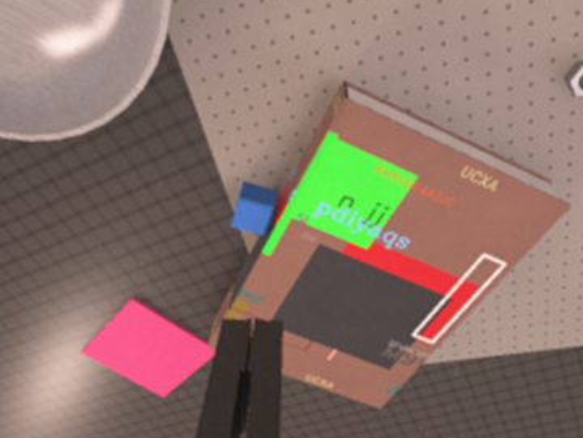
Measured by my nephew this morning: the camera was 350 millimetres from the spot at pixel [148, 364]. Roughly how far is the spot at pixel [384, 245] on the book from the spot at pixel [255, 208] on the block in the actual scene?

70 millimetres.

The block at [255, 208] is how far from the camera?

251 millimetres.

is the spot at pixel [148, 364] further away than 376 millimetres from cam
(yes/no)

No.

